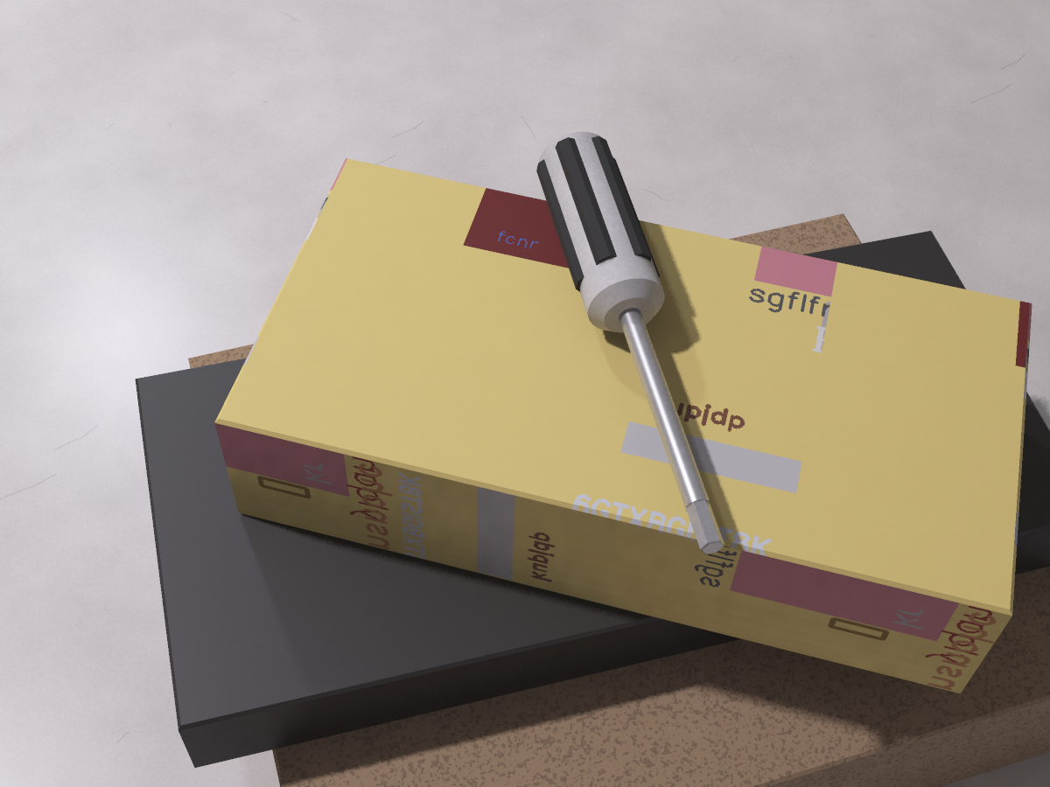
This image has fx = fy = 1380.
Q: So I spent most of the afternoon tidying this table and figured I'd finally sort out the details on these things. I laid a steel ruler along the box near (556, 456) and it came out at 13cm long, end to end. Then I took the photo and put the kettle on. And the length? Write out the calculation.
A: Real size = 13.0 cm, as given
There's nothing to calculate: the length is 13.0 cm.
